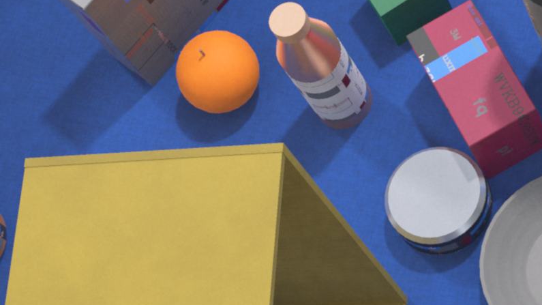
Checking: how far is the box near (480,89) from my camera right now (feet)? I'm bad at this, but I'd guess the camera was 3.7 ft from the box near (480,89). 4.6 ft
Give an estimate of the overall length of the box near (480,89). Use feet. 0.4 ft
